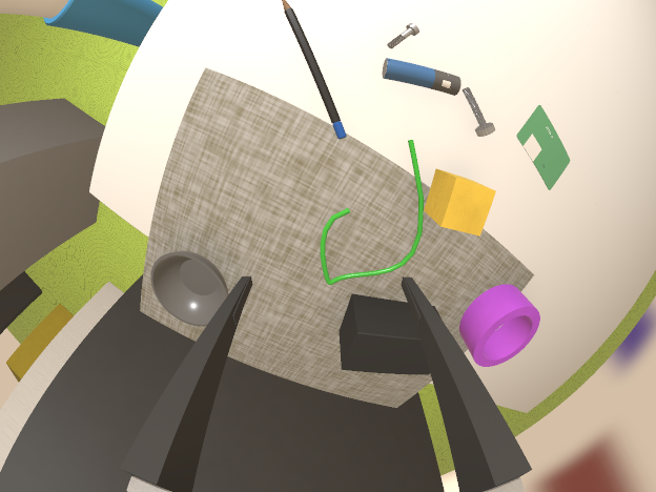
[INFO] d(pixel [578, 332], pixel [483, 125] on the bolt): 50.7 centimeters.
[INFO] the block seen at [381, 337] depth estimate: 22.2 centimeters.
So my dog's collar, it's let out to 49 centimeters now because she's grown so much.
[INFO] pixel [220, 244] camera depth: 24.6 centimeters.
